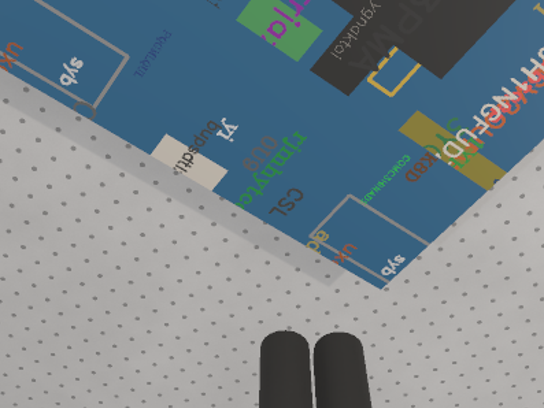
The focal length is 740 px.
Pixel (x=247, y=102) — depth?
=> Roughly 313 millimeters
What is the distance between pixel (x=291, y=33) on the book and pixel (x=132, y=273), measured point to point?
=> Roughly 176 millimeters
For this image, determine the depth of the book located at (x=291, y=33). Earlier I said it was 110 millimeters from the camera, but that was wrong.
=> Roughly 296 millimeters
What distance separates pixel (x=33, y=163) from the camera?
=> Roughly 366 millimeters
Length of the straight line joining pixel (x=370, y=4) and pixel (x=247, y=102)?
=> Roughly 64 millimeters
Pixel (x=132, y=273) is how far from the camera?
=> Roughly 407 millimeters
